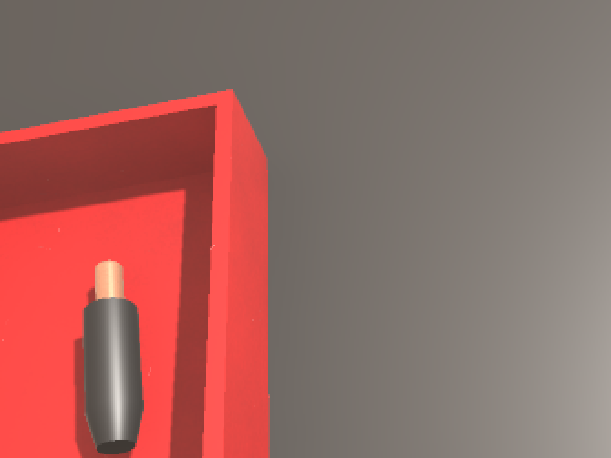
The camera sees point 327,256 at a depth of 17 centimeters.
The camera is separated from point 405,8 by 20 centimeters.
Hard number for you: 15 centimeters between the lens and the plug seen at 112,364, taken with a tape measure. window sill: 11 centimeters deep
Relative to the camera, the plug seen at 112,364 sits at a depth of 15 centimeters.
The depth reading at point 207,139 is 17 centimeters.
